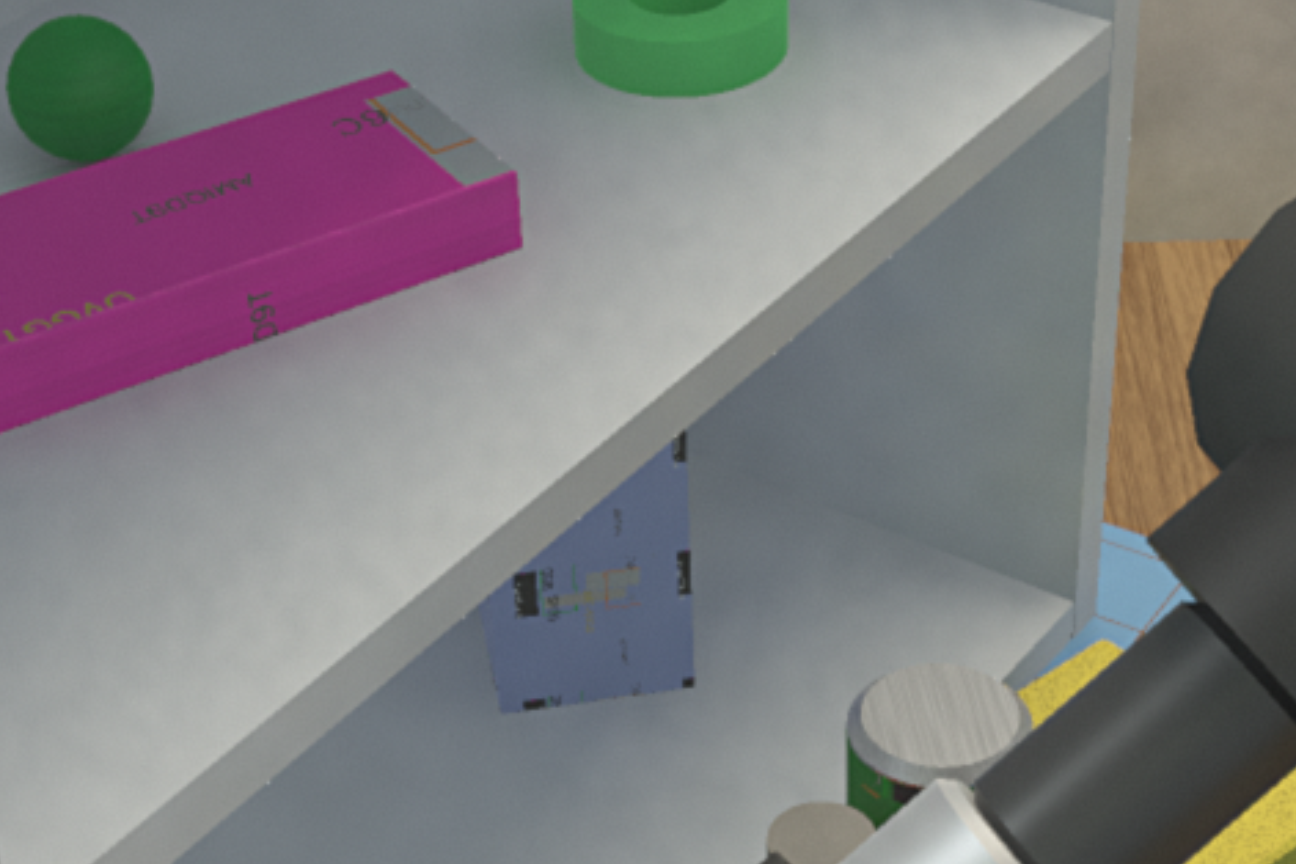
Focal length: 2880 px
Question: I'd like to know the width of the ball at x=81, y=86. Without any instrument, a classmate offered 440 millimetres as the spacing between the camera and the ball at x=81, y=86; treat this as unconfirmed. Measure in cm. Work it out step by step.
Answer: Depth ~ 83.7 cm
Edge pixels: (6, 88), (152, 88)
Apparent size = 152 - 6 = 146 px
Actual size = depth * apparent size / focal length = 83.7 * 146 / 2880 = 4.2 cm
